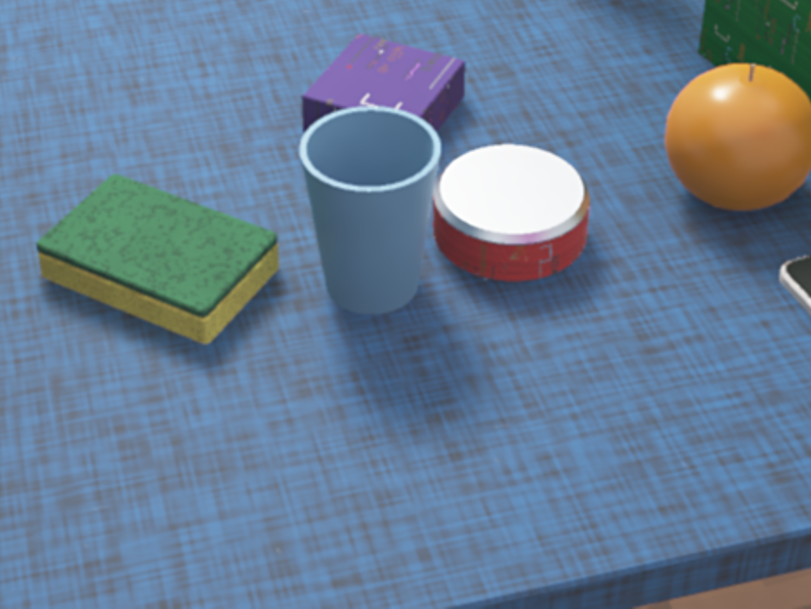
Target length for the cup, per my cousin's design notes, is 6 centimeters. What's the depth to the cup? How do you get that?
Physical size ≈ 10.7 cm
Edges: (343, 306), (377, 107)
Size in the image = sqrt((377 - 343)^2 + (306 - 107)^2) = 202 px
Focal length ≈ 1640 px
Depth = focal length * physical size / size in the image = 1640 * 10.7 / 202 = 86.9 cm
